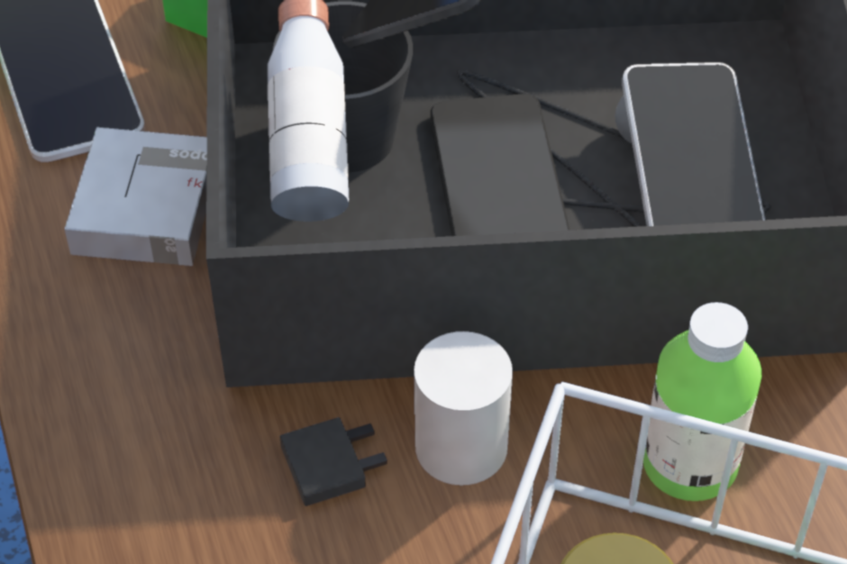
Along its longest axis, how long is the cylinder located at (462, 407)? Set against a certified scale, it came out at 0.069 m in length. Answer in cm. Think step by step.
Real size = 6.9 cm (given)
There's nothing to calculate: the length is 6.9 cm.
